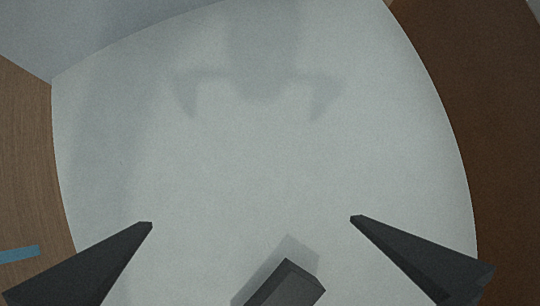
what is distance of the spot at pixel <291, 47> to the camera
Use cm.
25 cm

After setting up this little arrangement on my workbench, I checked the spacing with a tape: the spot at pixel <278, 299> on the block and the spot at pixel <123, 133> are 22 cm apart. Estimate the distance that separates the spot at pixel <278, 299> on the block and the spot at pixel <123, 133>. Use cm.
22 cm

